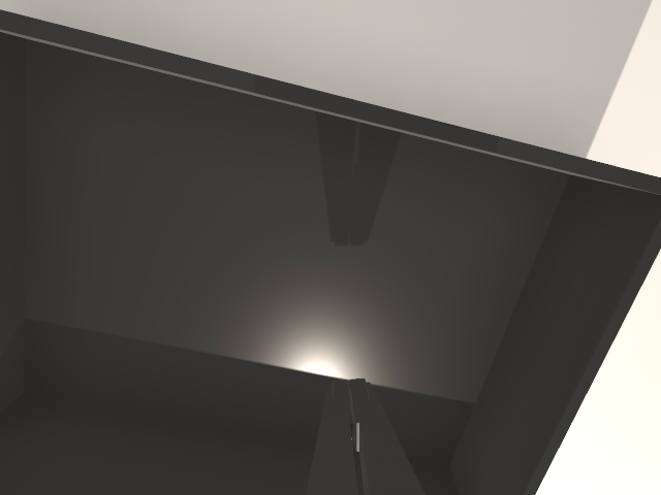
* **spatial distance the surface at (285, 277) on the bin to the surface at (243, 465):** 108 mm.
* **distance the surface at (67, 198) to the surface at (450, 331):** 215 mm.
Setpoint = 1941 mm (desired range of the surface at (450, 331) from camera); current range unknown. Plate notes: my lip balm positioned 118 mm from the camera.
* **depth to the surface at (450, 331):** 228 mm.
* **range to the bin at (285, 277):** 216 mm.
